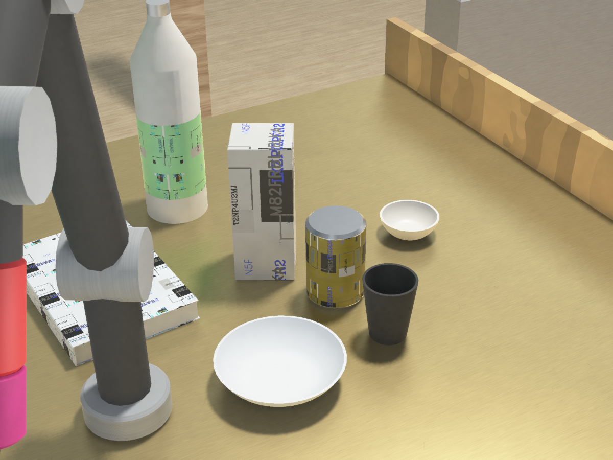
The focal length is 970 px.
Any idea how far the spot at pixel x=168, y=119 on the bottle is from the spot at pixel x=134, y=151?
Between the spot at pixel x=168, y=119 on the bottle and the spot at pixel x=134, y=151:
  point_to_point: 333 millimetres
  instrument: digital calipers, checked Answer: I get 333 millimetres.
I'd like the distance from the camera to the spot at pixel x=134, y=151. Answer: Depth: 1802 millimetres.
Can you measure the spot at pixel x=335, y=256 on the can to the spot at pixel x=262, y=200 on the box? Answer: 134 millimetres
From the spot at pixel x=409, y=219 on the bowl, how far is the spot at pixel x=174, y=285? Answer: Straight line: 415 millimetres.
